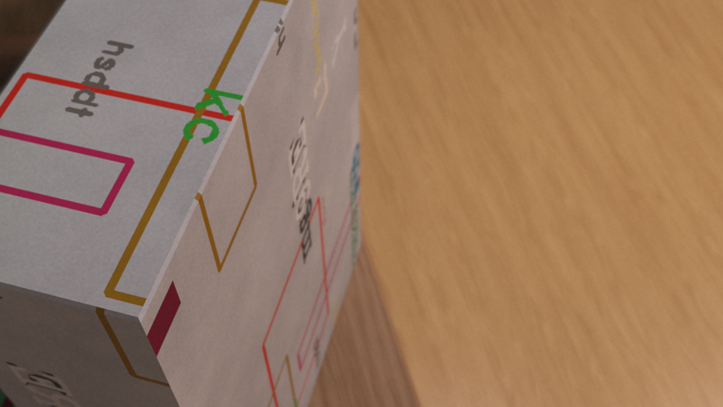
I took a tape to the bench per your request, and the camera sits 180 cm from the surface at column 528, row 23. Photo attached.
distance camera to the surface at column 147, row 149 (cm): 26
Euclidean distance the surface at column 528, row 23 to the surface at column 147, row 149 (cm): 164
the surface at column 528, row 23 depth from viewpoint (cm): 180
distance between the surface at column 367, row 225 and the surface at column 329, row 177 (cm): 109
